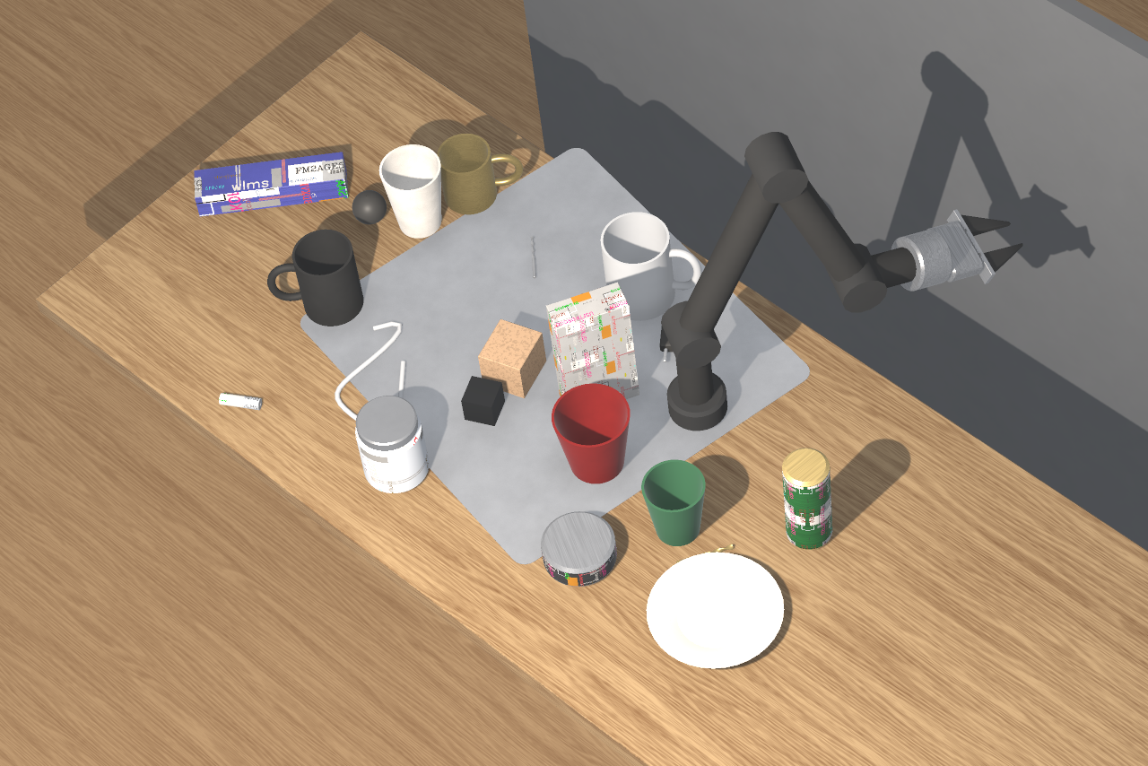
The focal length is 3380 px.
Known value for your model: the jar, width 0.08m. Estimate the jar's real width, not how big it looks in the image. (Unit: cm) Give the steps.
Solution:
Physical size ≈ 8.0 cm (your figure)
Answer: 8.0 cm
